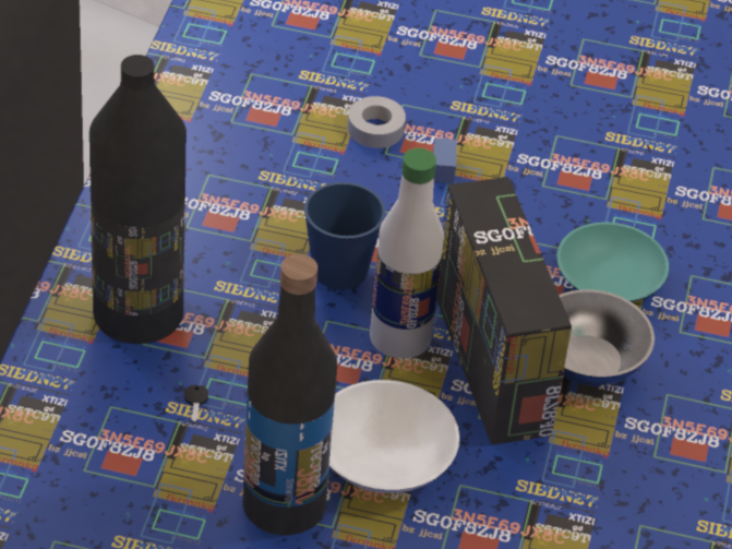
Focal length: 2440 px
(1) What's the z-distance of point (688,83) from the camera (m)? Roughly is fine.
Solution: Approximately 2.7 m
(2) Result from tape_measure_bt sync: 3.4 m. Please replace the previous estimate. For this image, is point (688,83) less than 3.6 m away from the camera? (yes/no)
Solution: Yes
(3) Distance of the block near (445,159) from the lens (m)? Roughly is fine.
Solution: Approximately 3.2 m
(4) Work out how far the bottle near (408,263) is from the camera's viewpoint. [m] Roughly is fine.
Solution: Approximately 2.9 m
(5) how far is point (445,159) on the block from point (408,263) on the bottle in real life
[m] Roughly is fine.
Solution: Approximately 0.4 m
